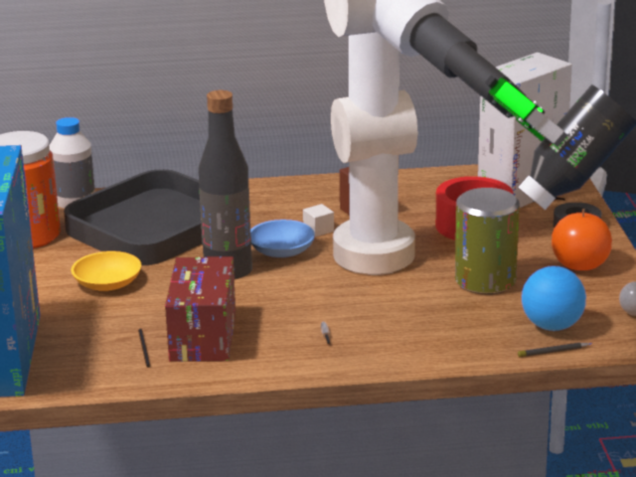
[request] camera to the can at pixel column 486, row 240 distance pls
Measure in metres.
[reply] 1.88
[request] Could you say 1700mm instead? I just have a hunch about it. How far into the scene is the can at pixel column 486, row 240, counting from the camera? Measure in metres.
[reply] 1.88
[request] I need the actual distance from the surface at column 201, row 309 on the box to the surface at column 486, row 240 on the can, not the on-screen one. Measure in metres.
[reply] 0.35
